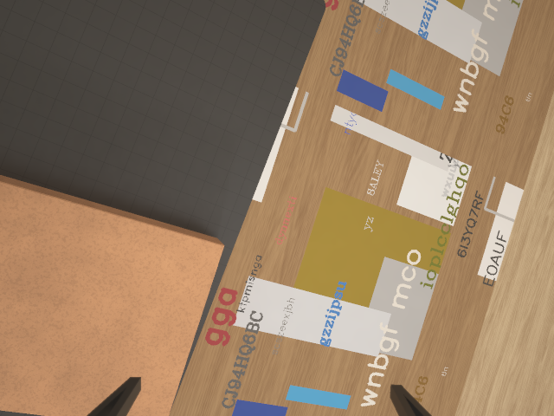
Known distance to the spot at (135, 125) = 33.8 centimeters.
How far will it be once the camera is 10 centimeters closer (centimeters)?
23.8
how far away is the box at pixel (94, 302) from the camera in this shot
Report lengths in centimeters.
29.5
